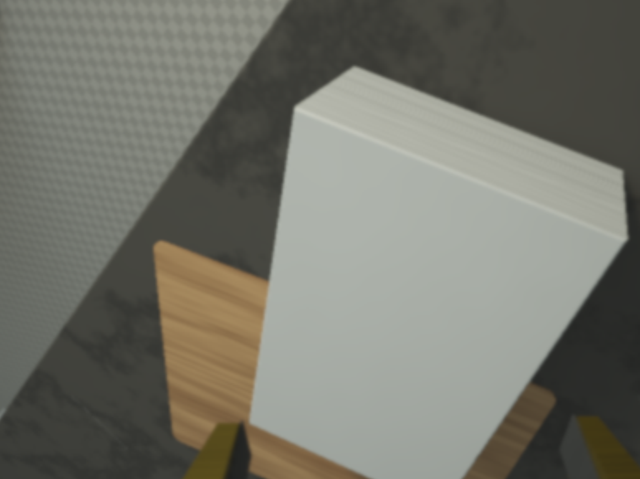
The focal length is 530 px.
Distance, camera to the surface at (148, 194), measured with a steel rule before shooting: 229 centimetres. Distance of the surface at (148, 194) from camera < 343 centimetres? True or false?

true

